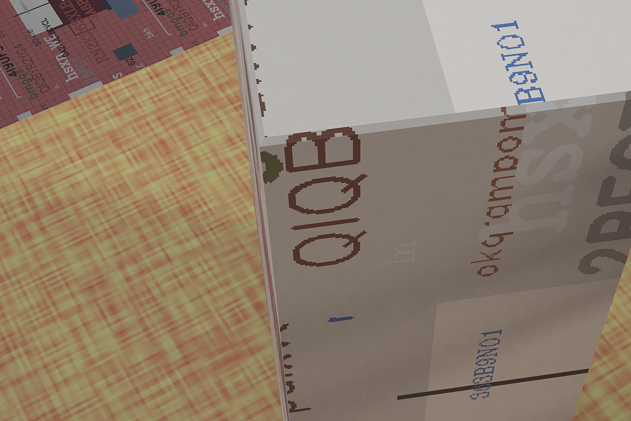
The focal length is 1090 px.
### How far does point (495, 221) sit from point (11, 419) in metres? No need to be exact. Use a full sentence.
Going straight from point (11, 419) to point (495, 221) covers 0.35 m.

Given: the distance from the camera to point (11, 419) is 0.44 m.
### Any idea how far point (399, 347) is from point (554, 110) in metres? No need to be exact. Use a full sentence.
Going straight from point (399, 347) to point (554, 110) covers 0.06 m.

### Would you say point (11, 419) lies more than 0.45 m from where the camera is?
nope

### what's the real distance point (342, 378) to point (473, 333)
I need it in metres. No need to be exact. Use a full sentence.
Measured in 3D, the distance from point (342, 378) to point (473, 333) is 0.02 m.

